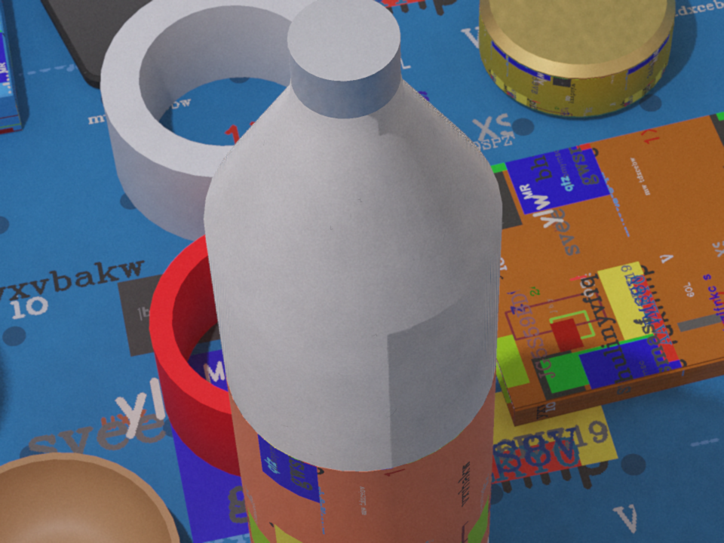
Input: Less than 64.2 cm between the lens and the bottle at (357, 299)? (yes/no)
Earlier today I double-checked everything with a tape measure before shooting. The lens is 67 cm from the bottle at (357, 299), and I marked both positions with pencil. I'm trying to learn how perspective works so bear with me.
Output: No
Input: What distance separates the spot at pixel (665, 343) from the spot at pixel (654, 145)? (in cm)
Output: Approx. 10.8 cm
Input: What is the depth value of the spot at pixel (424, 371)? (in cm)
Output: Approx. 70.3 cm
